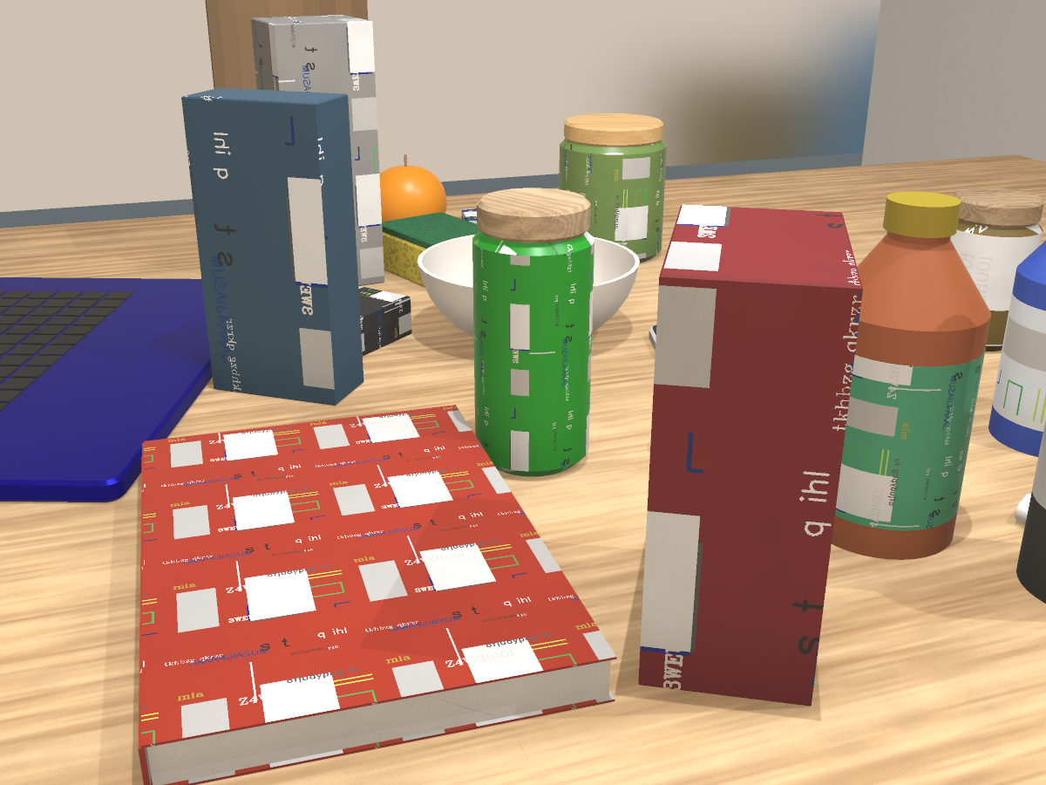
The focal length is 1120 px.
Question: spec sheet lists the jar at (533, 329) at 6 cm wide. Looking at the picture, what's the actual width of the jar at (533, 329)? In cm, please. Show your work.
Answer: Actual size = 6.0 cm, as given
Answer: 6.0 cm
